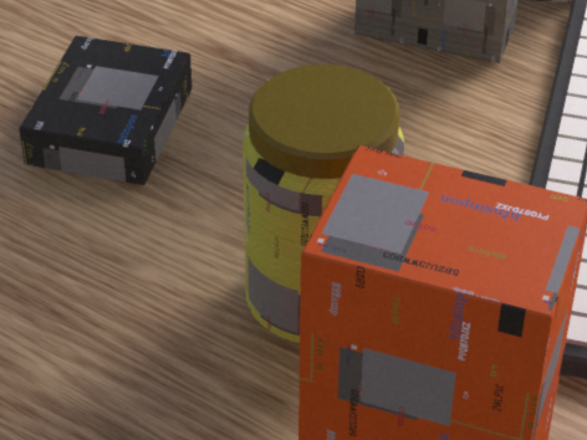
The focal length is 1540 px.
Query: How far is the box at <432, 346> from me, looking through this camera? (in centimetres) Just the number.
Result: 56.3
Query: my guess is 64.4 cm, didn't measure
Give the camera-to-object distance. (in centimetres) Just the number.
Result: 56.3
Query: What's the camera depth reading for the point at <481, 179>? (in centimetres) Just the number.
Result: 58.6
